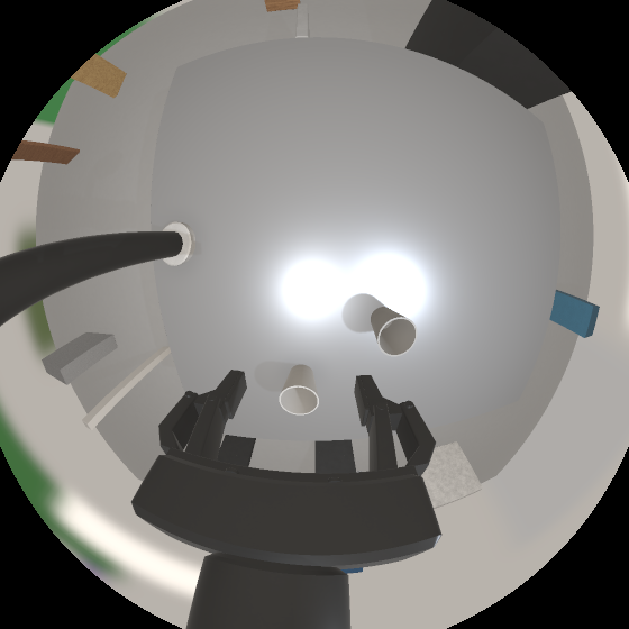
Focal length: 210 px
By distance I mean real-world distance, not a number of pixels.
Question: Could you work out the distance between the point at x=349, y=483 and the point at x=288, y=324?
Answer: About 371 mm

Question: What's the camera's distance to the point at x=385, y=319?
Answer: About 327 mm

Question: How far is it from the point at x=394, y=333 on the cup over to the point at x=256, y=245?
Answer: About 307 mm

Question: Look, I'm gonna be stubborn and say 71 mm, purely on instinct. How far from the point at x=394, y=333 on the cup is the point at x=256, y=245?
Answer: About 307 mm

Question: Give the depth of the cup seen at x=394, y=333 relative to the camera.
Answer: About 385 mm

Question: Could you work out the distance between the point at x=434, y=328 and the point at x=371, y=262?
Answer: About 209 mm

